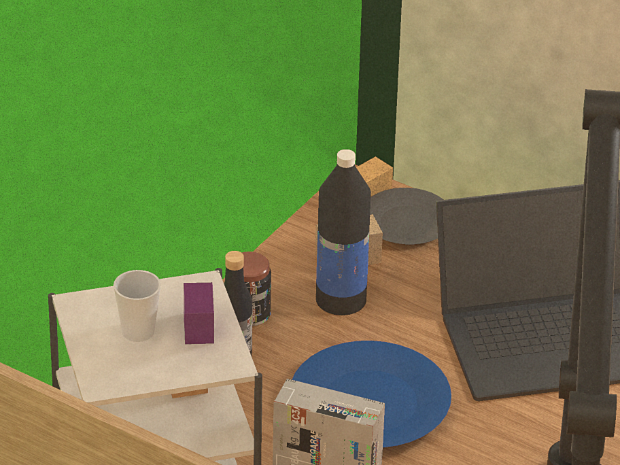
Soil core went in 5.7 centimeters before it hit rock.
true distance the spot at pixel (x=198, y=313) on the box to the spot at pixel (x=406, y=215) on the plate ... 89 centimeters
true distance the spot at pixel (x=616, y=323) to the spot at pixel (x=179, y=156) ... 201 centimeters
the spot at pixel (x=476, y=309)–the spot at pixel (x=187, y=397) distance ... 65 centimeters
